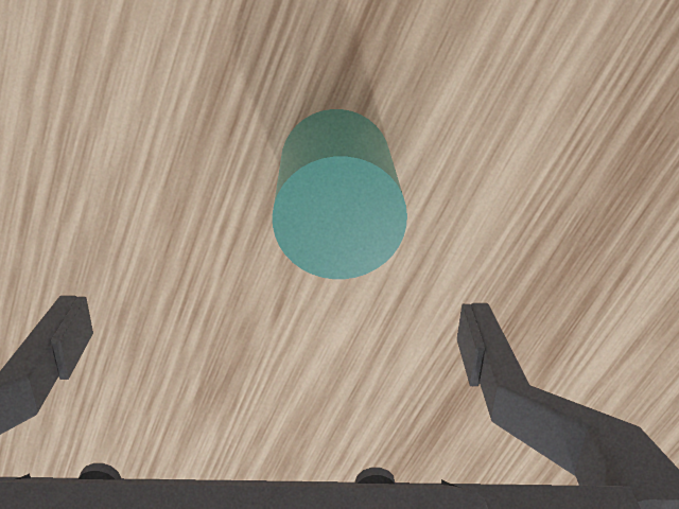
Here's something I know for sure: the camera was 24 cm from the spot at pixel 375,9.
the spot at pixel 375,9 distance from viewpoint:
24 cm
